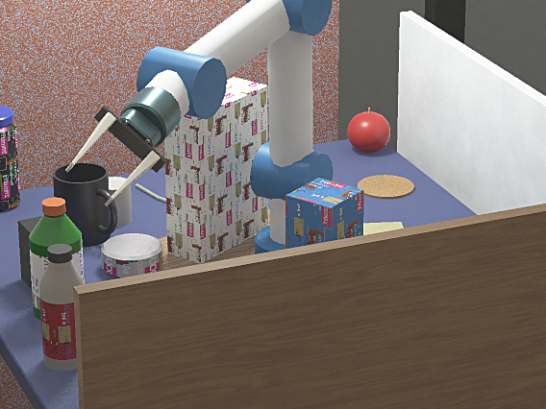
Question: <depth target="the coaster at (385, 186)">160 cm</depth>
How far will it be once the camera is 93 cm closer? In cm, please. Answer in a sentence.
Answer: That would be 67 cm.

